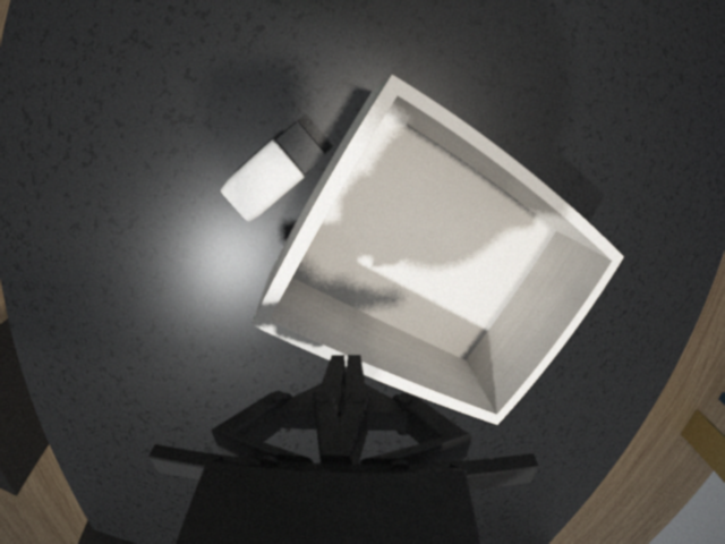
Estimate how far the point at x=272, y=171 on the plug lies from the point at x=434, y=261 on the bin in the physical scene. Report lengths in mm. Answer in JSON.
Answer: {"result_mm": 96}
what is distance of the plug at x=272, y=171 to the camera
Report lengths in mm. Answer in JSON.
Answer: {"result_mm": 165}
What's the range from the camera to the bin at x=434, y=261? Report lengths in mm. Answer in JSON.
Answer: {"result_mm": 200}
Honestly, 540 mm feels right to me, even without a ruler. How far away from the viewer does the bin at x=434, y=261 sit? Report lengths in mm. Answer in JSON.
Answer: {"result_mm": 200}
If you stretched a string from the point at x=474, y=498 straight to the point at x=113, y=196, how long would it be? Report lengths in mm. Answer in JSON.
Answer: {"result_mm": 365}
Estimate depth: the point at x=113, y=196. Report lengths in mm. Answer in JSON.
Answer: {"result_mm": 171}
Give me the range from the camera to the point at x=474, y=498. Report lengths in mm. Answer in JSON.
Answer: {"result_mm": 293}
